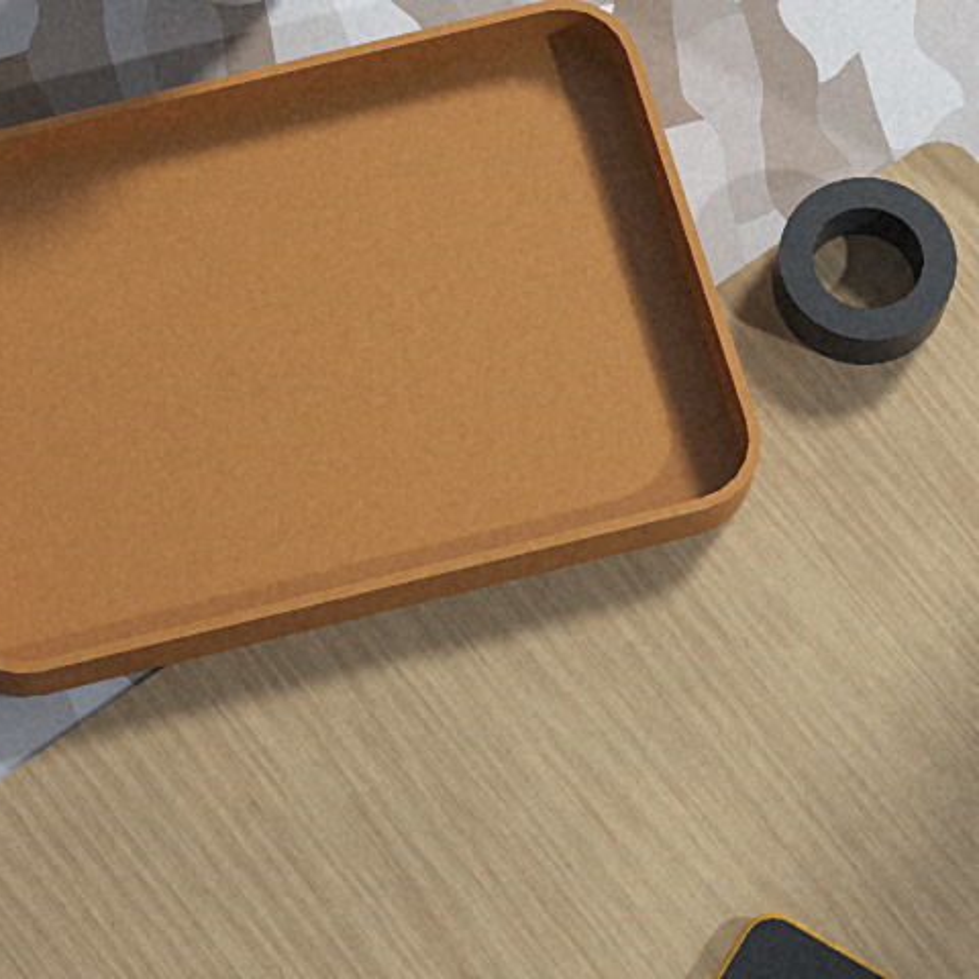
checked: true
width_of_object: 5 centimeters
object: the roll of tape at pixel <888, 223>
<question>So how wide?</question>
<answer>5 centimeters</answer>
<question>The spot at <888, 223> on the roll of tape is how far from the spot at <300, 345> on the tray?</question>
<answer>17 centimeters</answer>
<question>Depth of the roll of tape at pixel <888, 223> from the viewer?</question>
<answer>139 centimeters</answer>
